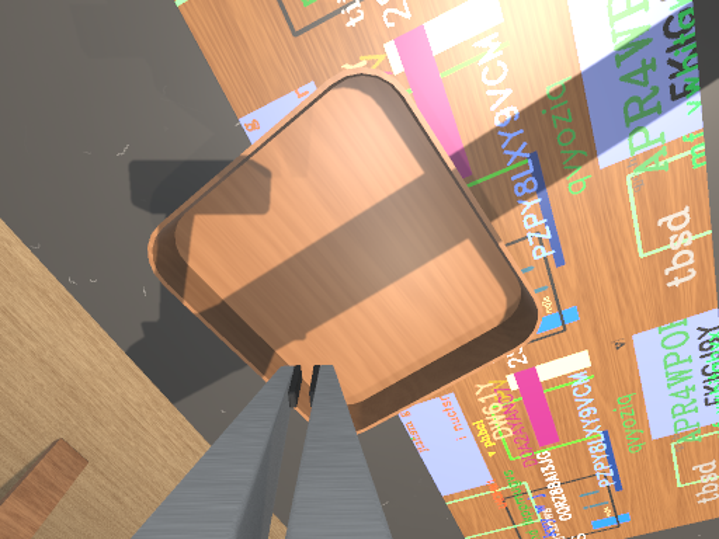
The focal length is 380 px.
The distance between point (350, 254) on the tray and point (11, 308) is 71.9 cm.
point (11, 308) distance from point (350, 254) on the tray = 71.9 cm
